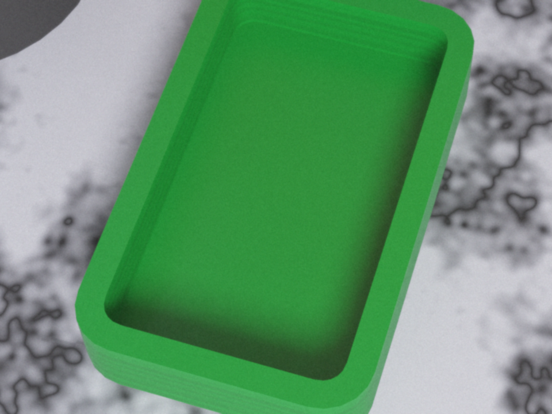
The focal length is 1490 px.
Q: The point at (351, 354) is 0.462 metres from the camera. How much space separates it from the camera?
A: 0.462 metres
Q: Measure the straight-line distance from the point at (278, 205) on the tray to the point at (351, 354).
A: 0.074 metres
